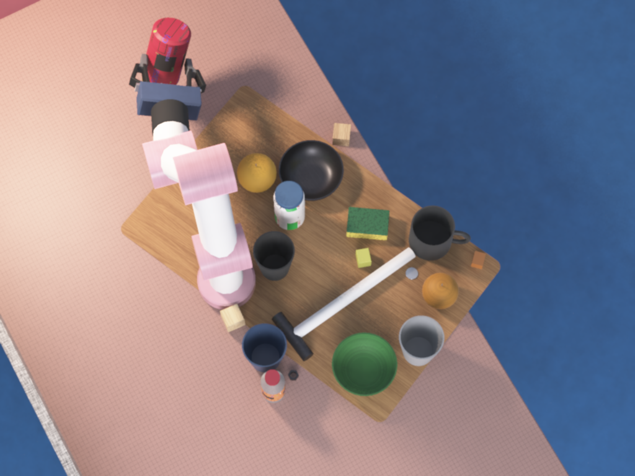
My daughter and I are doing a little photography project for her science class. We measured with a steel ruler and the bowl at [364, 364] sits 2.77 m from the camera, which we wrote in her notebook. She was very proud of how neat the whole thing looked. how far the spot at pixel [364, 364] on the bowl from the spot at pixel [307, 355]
0.1 m
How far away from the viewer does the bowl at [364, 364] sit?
2.77 m
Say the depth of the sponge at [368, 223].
2.83 m
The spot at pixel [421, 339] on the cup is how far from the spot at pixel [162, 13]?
0.81 m
